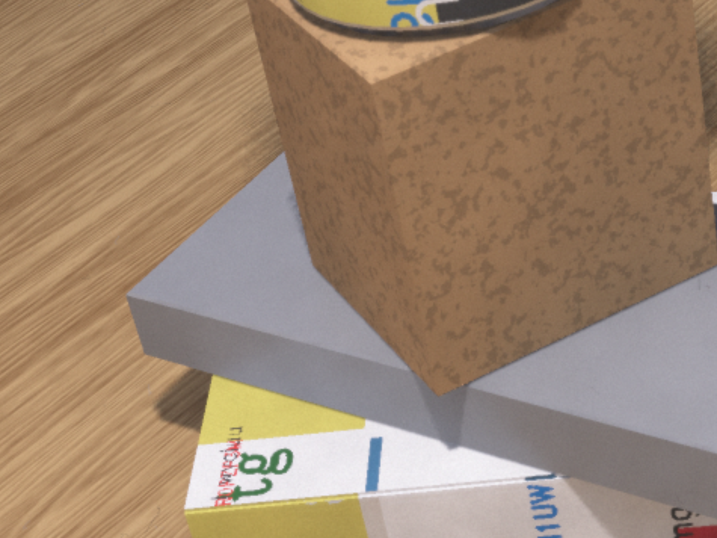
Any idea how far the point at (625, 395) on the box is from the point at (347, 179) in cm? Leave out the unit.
8.8
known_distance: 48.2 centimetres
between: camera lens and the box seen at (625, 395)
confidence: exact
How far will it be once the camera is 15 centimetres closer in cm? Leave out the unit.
33.2
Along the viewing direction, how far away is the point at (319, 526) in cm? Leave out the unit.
51.4
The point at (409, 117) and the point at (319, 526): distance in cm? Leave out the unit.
12.3
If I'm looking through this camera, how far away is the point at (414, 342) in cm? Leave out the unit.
49.4
